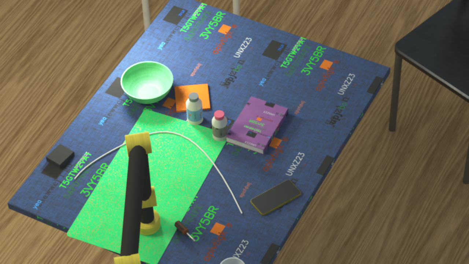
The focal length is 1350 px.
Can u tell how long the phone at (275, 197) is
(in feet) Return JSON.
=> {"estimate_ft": 0.5}
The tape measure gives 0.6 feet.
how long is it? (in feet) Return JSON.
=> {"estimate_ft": 0.6}
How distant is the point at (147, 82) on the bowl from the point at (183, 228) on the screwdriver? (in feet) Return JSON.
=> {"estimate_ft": 2.6}
